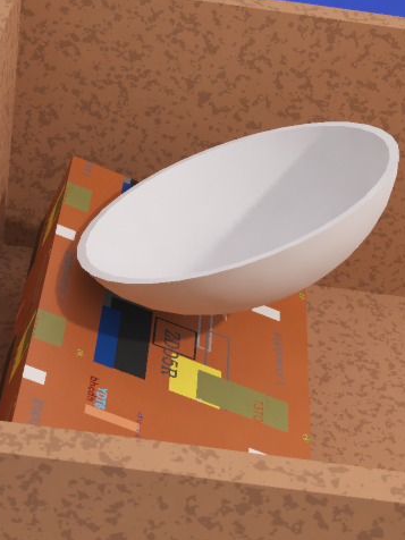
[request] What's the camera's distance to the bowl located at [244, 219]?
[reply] 516 millimetres
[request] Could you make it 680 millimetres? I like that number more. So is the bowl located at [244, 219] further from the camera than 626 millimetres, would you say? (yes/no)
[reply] no
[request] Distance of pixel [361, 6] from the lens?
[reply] 2698 millimetres
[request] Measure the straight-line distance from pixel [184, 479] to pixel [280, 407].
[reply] 150 millimetres
